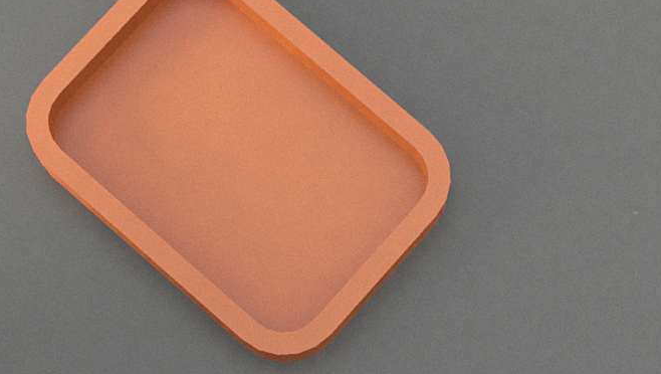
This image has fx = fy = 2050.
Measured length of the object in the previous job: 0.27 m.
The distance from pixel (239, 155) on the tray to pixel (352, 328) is 0.07 m.
